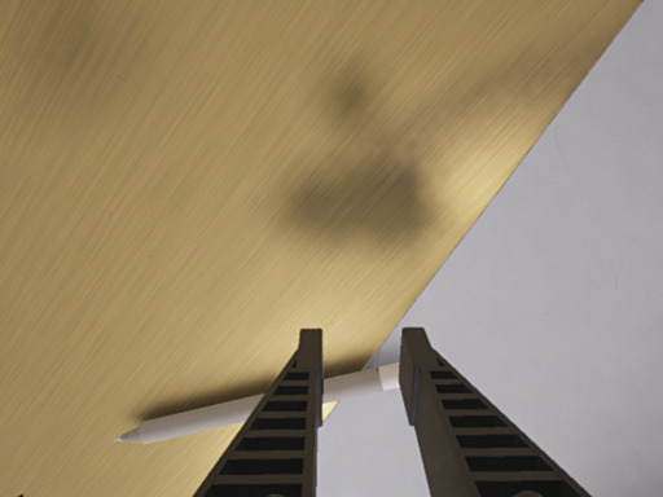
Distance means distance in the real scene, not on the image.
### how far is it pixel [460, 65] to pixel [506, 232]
2.6 in

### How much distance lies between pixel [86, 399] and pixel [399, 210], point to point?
6.9 in

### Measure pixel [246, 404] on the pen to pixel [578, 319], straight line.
5.8 in

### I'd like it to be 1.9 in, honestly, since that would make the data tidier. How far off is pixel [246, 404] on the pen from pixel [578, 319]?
5.8 in

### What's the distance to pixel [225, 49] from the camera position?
5.8 in

